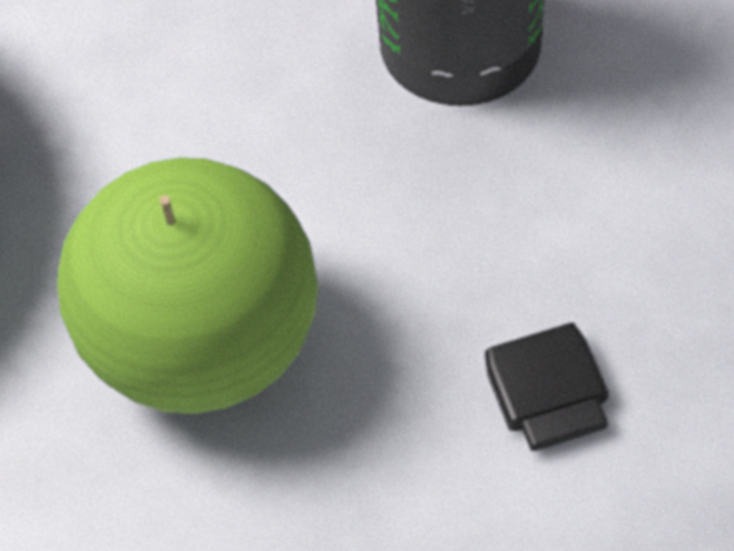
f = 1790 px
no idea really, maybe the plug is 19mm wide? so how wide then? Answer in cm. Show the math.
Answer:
Depth ≈ 49.7 cm
Opposite edges: (499, 403), (600, 370)
Span in the image = sqrt((600 - 499)^2 + (403 - 370)^2) = 106 px
Actual span = depth * span in the image / focal length = 49.7 * 106 / 1790 = 2.9 cm
